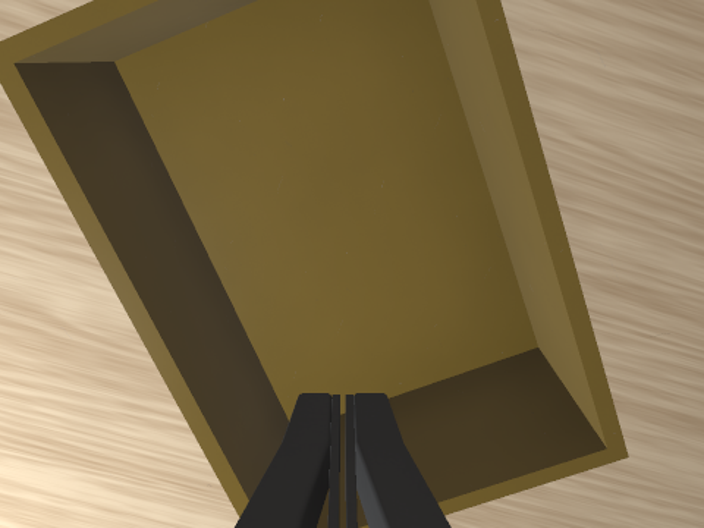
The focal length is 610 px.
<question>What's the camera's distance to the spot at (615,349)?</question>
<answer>299mm.</answer>
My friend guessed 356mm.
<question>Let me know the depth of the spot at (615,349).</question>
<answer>299mm.</answer>
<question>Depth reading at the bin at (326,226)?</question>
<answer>274mm.</answer>
